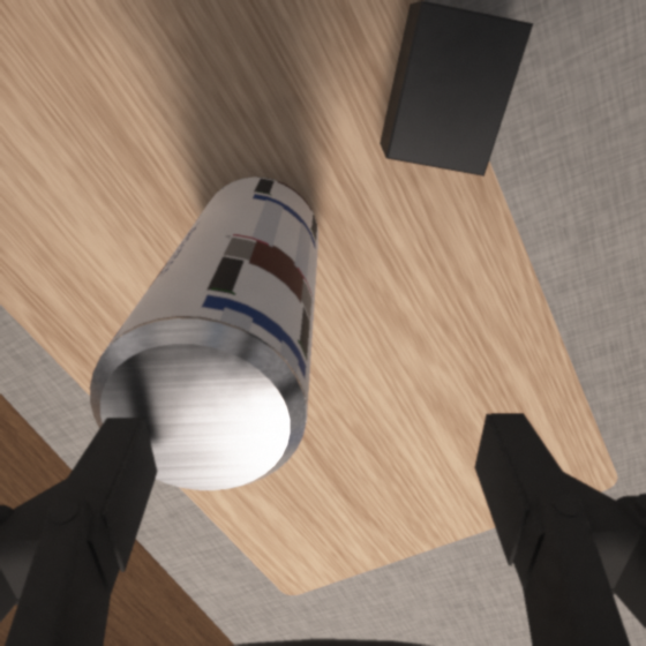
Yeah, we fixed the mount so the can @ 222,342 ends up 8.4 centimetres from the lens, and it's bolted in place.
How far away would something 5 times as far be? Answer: 42 centimetres.
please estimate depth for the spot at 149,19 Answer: 14.6 centimetres.
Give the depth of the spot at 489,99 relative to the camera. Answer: 13.4 centimetres.
